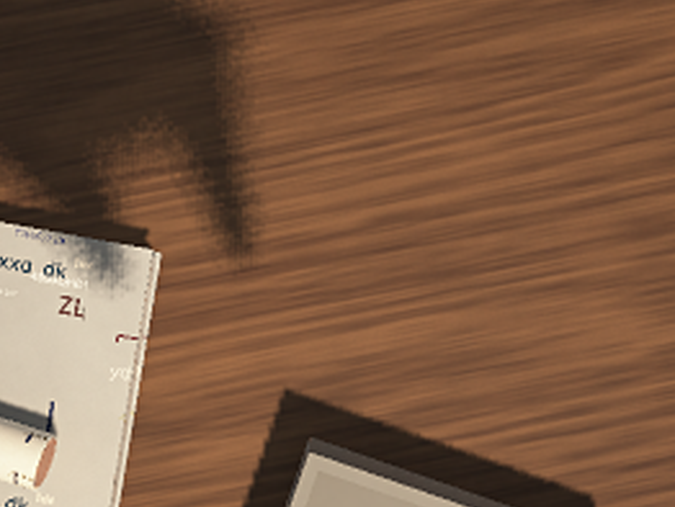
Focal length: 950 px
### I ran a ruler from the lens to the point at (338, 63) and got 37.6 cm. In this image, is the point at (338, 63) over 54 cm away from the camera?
no

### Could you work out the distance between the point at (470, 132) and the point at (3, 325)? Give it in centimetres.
approx. 19.1 cm

